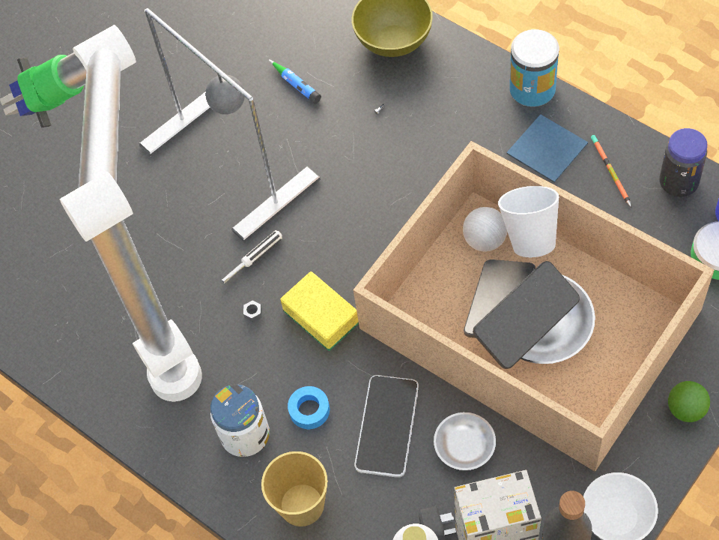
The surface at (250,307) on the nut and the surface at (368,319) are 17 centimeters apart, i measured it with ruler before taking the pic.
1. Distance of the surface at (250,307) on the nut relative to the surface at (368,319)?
That's given as 17 centimeters.
